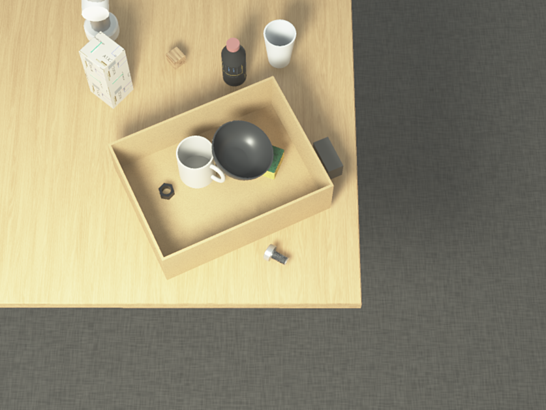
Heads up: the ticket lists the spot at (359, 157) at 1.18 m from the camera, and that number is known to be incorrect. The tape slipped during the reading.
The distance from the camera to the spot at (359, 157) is 3.49 m.
